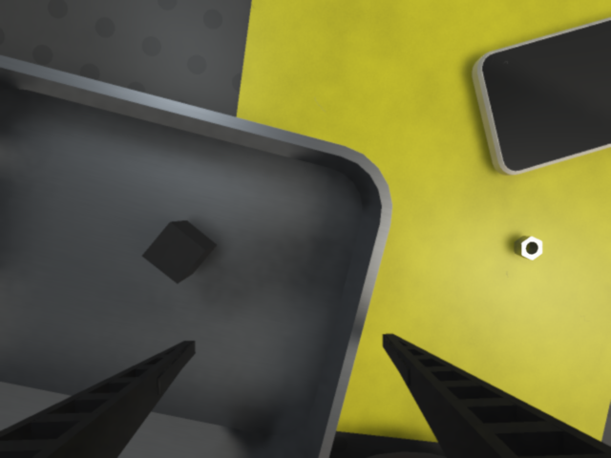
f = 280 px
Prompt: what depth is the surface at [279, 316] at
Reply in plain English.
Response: The camera is separated from the surface at [279, 316] by 0.179 meters.

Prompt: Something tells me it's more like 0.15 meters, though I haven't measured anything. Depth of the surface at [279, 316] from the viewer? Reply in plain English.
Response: Seen from the camera, the surface at [279, 316] lies at a depth of 0.179 meters.

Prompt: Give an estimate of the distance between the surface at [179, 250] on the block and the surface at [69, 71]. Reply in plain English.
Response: Taking depth into account, the surface at [179, 250] on the block and the surface at [69, 71] are 0.128 meters apart.

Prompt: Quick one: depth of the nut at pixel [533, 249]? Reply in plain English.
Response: The distance between the lens and the nut at pixel [533, 249] is 0.183 meters.

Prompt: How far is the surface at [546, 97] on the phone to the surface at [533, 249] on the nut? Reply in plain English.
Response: Straight-line distance, the surface at [546, 97] on the phone to the surface at [533, 249] on the nut: 0.093 meters.

